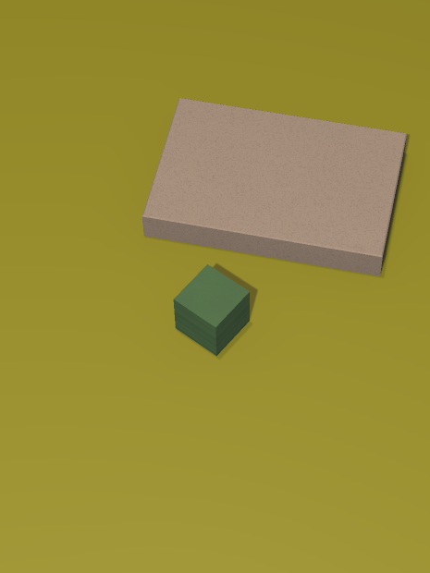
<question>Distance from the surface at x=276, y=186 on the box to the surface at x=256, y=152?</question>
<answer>2.9 centimetres</answer>
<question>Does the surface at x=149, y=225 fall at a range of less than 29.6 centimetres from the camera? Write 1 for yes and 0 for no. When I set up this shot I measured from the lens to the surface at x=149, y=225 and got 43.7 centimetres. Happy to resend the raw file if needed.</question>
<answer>0</answer>
